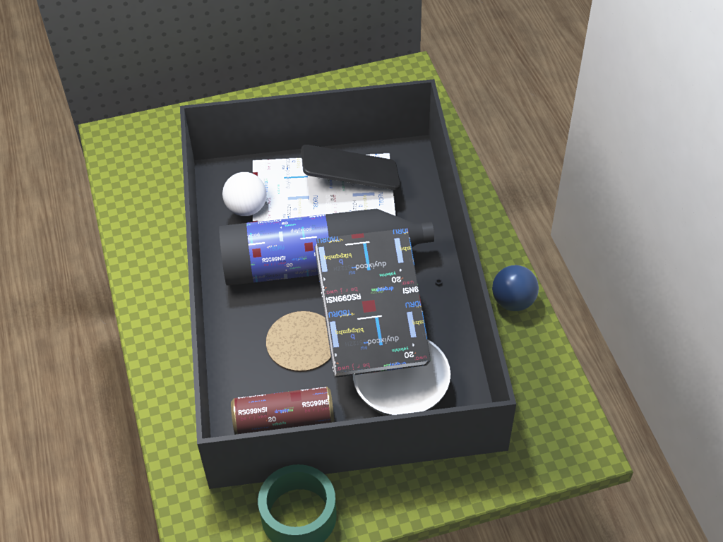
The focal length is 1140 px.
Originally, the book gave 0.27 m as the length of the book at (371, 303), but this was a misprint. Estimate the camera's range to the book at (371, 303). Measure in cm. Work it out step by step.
Real span ≈ 19.3 cm
Endpoints: (362, 234), (382, 370)
Apparent span = √((382 - 362)² + (370 - 234)²) = 137 px
Depth = focal length × real span / apparent span = 1140 × 19.3 / 137 = 160.6 cm
